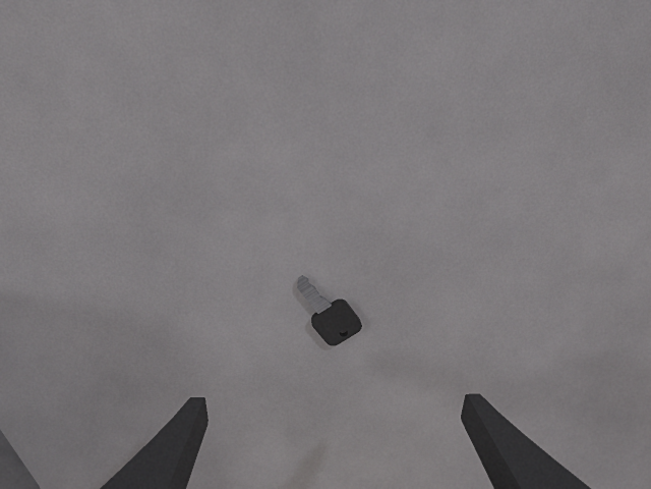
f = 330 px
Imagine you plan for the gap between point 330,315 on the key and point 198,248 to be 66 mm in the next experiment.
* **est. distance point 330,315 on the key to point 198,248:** 63 mm
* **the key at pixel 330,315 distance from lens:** 149 mm
